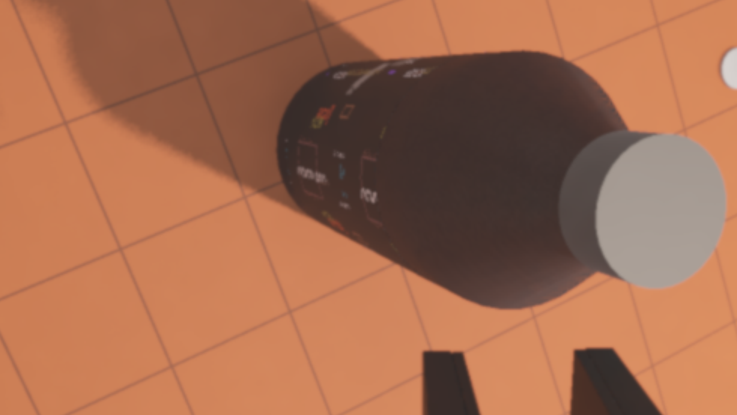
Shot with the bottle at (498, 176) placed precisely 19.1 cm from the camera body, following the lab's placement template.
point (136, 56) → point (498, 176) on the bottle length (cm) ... 16.3
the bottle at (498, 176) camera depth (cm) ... 19.1
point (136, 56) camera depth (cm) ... 30.4
